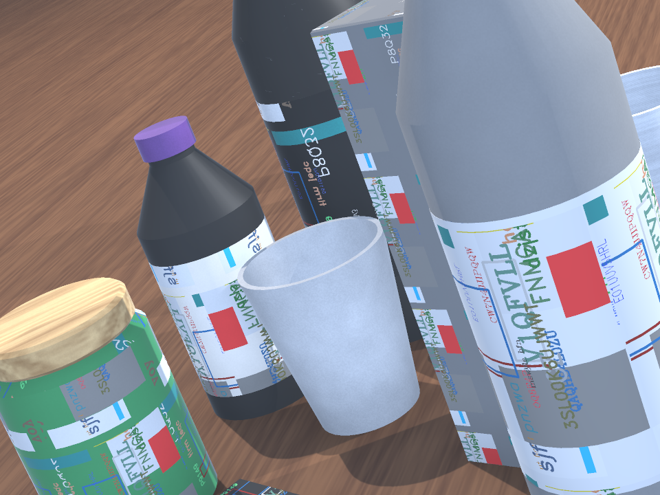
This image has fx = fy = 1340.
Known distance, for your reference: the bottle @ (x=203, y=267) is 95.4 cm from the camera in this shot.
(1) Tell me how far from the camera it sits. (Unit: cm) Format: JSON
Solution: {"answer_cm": 95.4}
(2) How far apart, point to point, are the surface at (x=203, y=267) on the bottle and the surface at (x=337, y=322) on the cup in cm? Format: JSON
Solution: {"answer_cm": 12.9}
